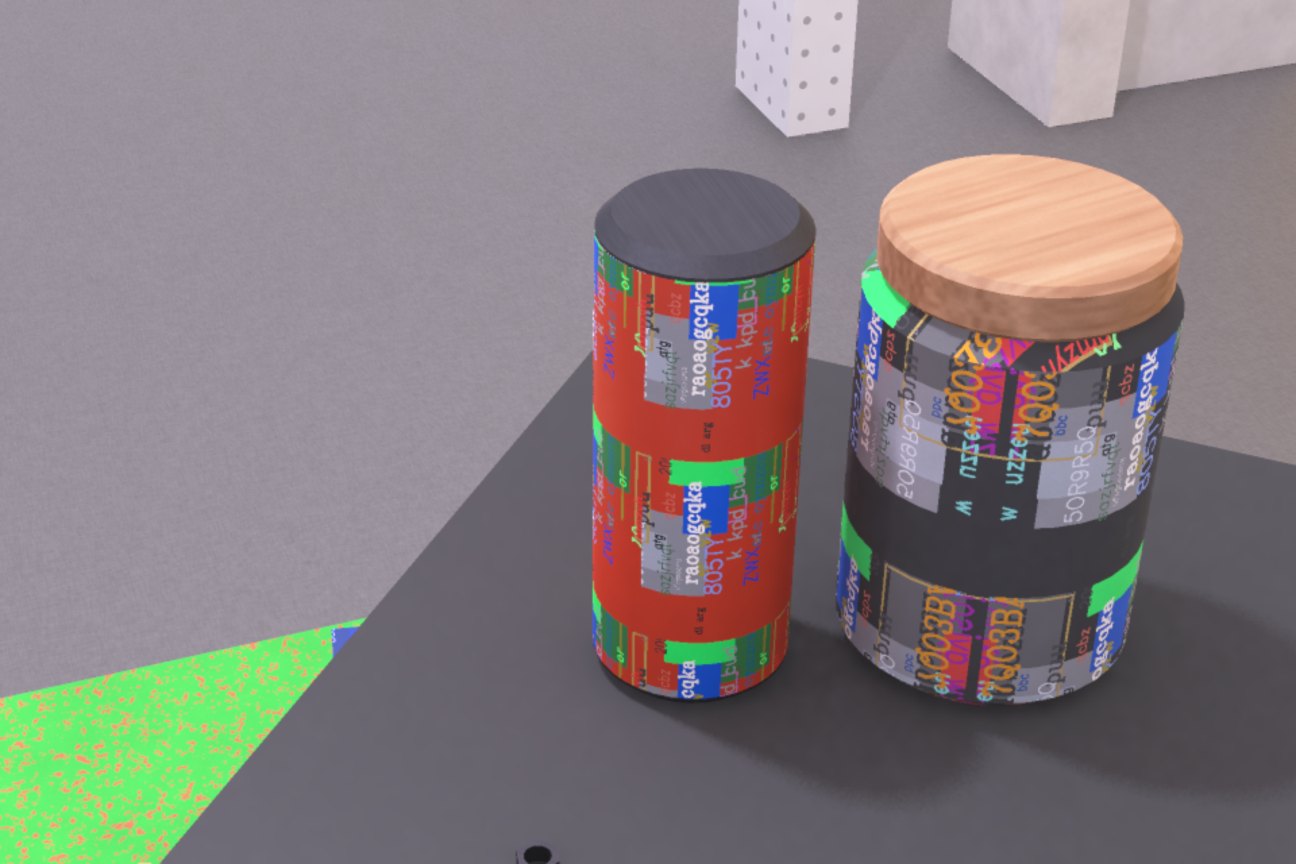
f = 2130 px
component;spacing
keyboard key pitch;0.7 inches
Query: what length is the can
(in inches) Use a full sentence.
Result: The longest visible dimension of the can is 5.5 inches.
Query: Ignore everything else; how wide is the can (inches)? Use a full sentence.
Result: The physical width of the can comes out to 2 inches.
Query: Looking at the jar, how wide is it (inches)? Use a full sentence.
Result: The physical width of the jar comes out to 3 inches.
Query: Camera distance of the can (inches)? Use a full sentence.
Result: The camera is separated from the can by 20 inches.
